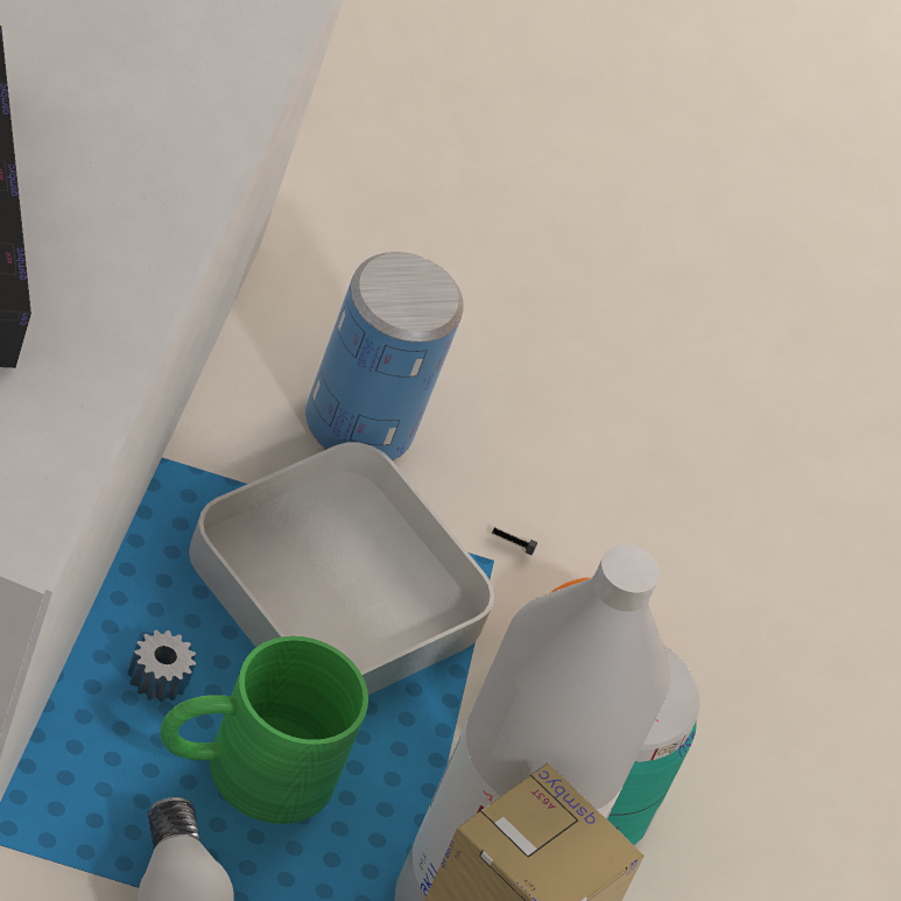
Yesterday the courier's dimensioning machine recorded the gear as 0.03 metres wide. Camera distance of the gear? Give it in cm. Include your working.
Real span ≈ 3.0 cm (your figure)
Edges: (132, 656), (191, 675)
Apparent span = √((191 − 132)² + (675 − 656)²) = 62 px
Focal length ≈ 4900 px
Distance from the camera = focal length × real span ÷ apparent span = 4900 × 3.0 ÷ 62 = 237.1 cm
